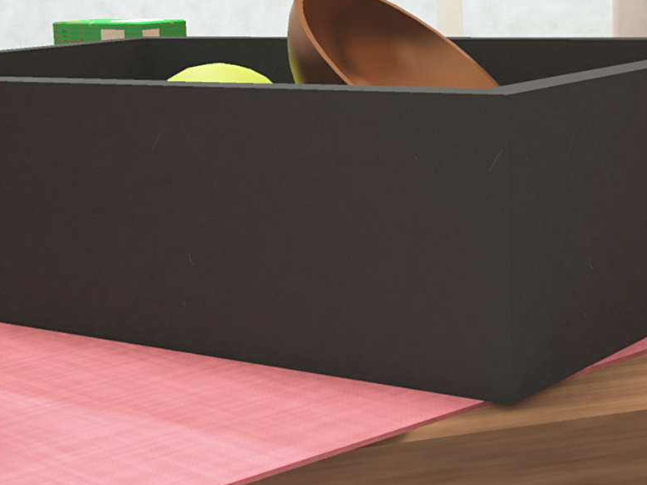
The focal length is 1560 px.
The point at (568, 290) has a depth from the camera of 0.395 meters.
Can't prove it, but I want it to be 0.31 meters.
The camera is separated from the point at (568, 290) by 0.395 meters.
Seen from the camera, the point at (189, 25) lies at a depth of 4.123 meters.
